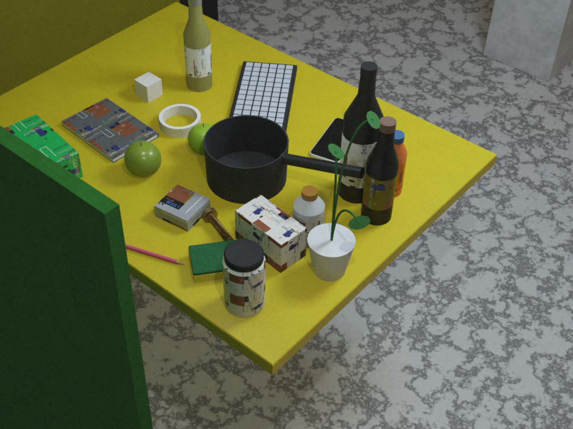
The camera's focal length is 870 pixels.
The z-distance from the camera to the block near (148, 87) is 194 cm.
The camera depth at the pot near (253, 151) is 184 cm.
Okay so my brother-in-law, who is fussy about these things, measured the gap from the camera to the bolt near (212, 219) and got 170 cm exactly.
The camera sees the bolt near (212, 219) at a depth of 170 cm.
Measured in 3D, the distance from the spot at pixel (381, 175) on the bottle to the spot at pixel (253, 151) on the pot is 36 cm.
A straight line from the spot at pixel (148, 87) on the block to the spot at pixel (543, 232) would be 140 cm long.
